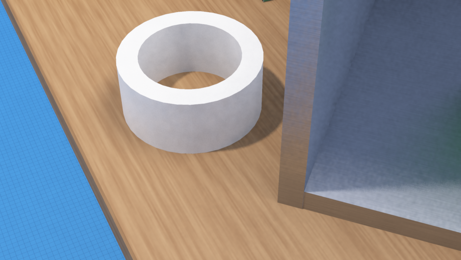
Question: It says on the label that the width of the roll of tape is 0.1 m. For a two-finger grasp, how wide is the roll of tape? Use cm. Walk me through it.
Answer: Real size = 10.0 cm (your figure)
Answer: 10.0 cm
